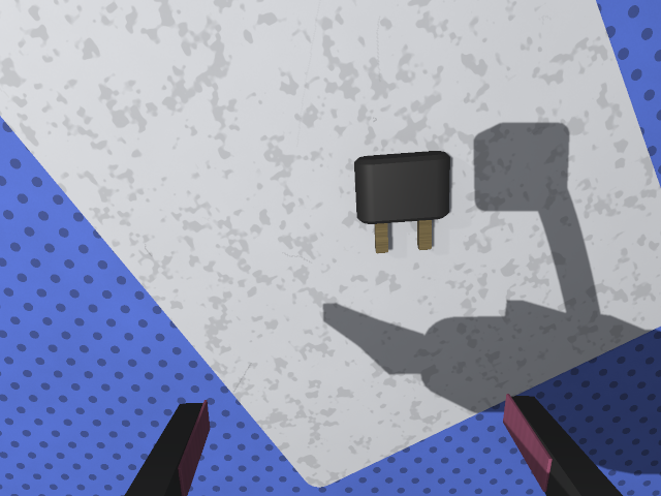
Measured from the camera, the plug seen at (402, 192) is 21 centimetres away.
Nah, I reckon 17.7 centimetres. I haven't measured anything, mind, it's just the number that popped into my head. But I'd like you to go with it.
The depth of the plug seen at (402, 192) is 21 centimetres.
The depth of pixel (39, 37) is 19.9 centimetres.
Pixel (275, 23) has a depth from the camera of 19.9 centimetres.
